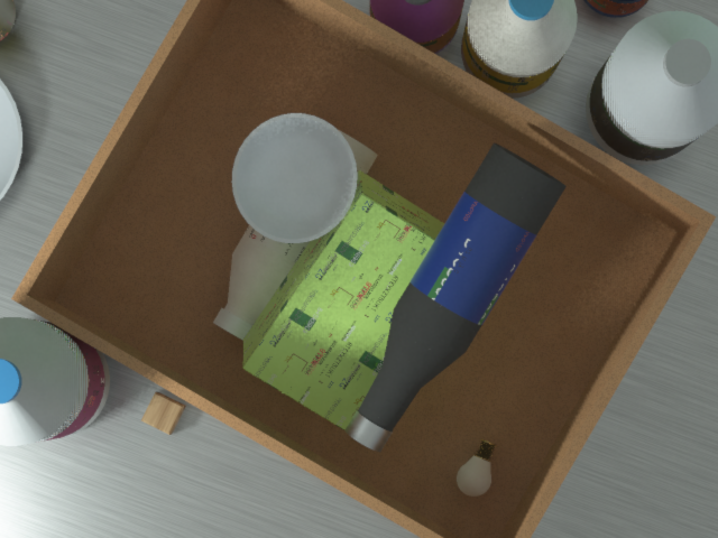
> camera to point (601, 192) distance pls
Approximately 2.1 m.
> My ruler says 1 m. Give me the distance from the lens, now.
1 m.
